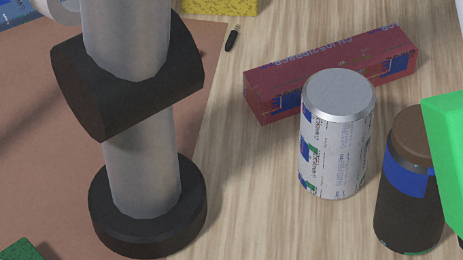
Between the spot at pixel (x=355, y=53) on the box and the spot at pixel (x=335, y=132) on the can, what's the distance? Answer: approximately 181 millimetres
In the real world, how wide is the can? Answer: approximately 64 millimetres
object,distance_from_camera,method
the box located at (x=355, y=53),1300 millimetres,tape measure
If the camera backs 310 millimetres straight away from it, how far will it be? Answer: 1610 millimetres
